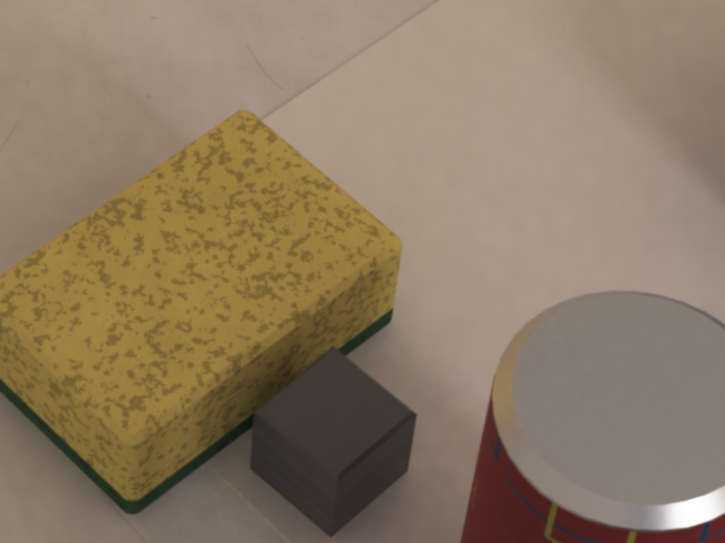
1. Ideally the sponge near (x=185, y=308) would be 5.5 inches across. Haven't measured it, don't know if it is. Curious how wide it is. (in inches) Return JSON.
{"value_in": 2.8}
